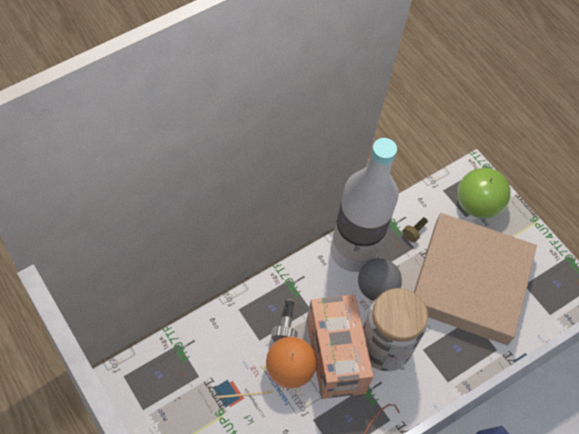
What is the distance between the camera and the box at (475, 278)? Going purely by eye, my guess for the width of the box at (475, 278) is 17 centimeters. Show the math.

Real span ≈ 15.6 cm
Endpoints: (423, 262), (524, 295)
Span in pixels = sqrt((524 - 423)^2 + (295 - 262)^2) = 106 px
Focal length ≈ 850 px
Depth = focal length * real span / span in pixels = 850 * 15.6 / 106 = 125.1 cm
